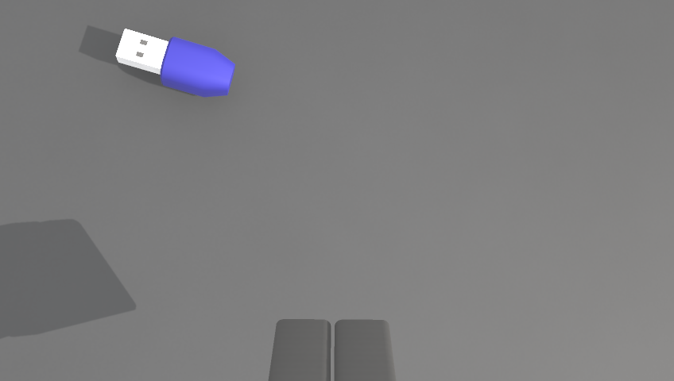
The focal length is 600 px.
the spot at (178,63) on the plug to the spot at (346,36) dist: 53 millimeters
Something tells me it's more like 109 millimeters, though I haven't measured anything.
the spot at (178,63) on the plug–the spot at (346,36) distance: 53 millimeters
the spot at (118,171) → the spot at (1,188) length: 28 millimeters
